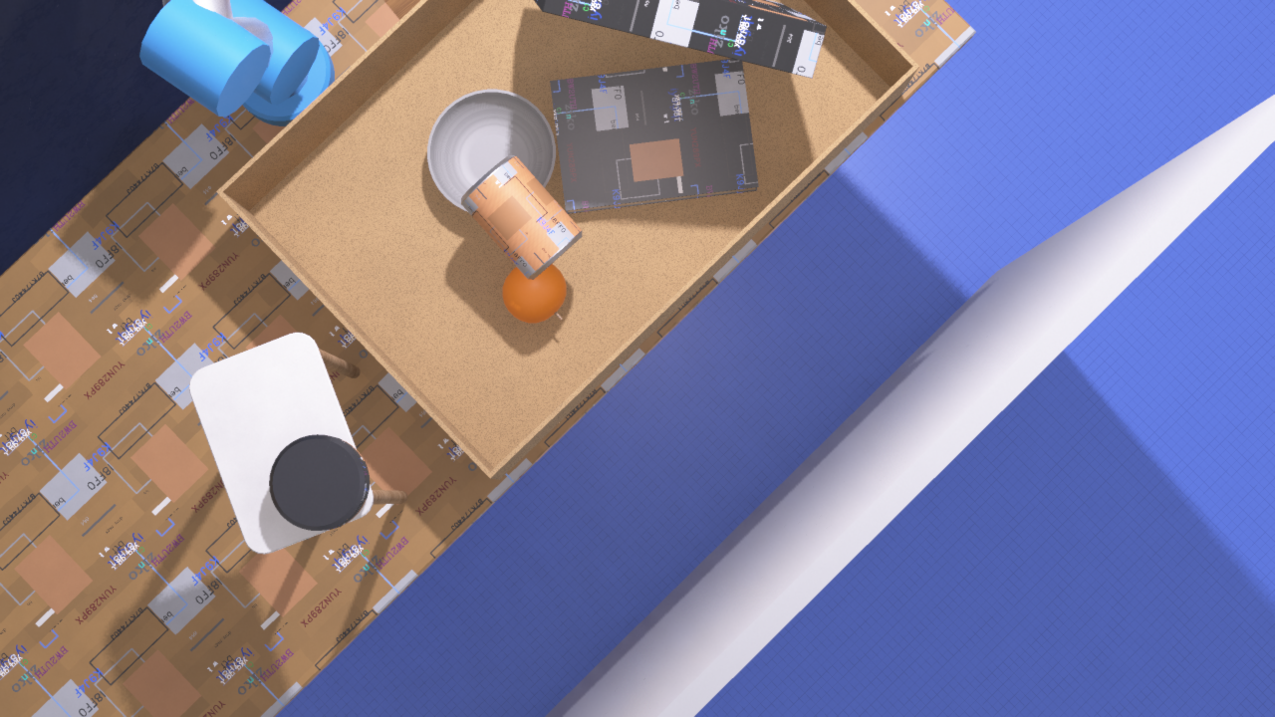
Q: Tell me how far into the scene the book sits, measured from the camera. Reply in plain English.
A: Roughly 1.84 m from the viewpoint.
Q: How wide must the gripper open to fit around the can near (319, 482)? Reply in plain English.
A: Probably around 0.09 m.
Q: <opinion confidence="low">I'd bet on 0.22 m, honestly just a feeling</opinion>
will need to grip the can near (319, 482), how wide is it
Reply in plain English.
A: 0.09 m
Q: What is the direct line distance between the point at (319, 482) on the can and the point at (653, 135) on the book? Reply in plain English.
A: Straight line: 0.56 m.
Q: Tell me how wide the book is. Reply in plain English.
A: It measures about 0.14 m.
